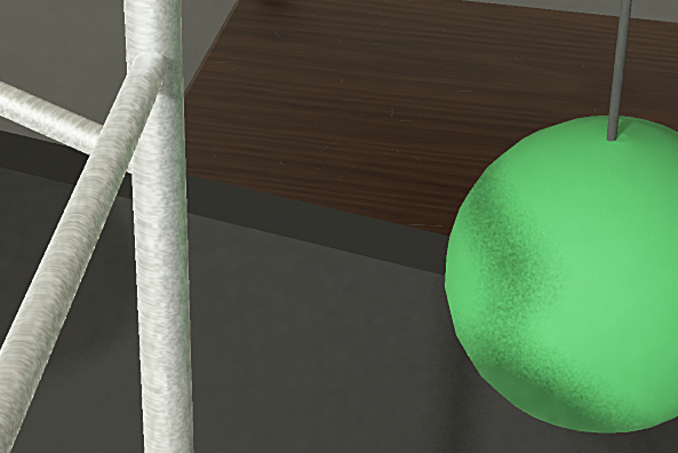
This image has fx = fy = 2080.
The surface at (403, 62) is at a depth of 166 centimeters.
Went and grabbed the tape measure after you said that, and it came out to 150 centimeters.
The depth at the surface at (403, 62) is 150 centimeters.
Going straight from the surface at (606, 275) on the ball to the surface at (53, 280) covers 14.5 centimeters.
